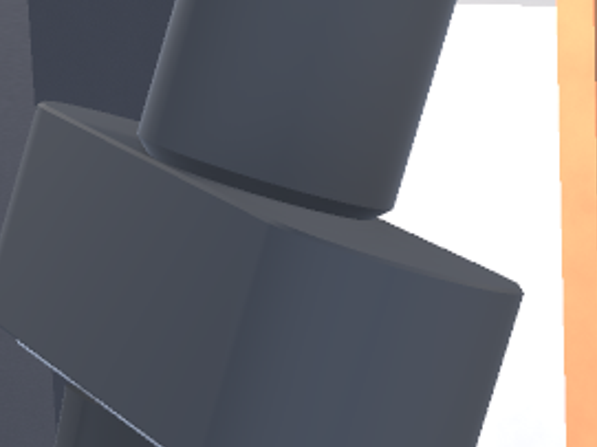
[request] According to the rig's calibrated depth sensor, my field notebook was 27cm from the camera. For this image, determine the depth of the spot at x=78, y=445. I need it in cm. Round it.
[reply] 55cm
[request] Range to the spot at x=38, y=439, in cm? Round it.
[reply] 345cm
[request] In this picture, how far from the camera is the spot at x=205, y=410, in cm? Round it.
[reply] 48cm
